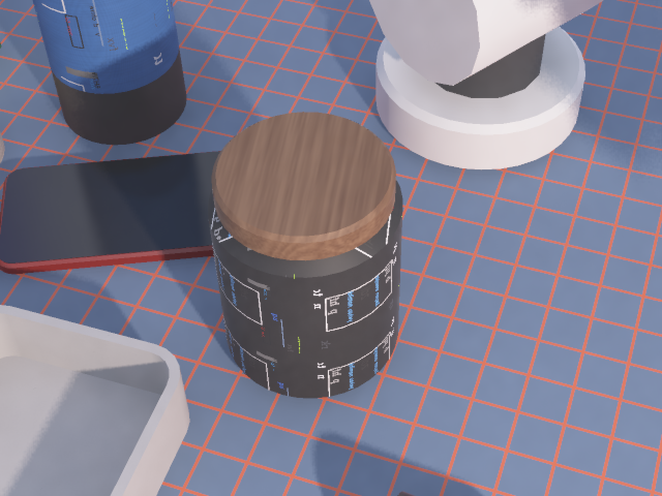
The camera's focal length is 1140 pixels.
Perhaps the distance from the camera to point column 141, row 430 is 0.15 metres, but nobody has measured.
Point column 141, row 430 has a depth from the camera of 0.54 metres.
